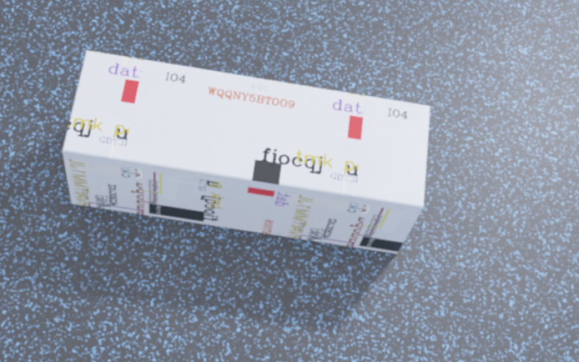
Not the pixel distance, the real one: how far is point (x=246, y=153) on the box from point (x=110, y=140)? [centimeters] 7.5
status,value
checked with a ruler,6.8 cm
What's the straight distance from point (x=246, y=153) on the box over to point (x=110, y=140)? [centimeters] 6.8
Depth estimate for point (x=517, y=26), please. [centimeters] 65.6
